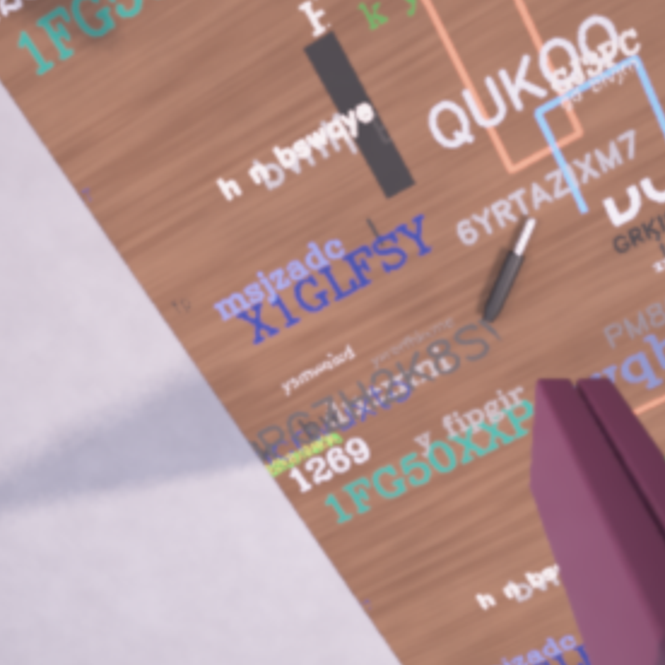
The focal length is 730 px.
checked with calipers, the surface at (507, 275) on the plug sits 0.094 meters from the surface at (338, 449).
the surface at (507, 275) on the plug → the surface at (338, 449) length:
0.094 meters
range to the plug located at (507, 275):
0.251 meters
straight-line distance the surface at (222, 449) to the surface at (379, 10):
0.893 meters
